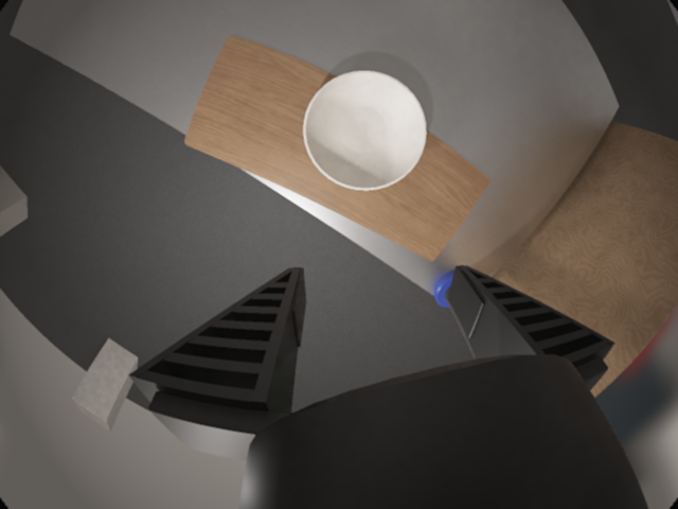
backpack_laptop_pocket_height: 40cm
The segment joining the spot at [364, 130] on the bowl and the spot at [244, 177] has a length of 99cm.
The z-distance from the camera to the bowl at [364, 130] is 38cm.
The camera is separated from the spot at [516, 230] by 48cm.
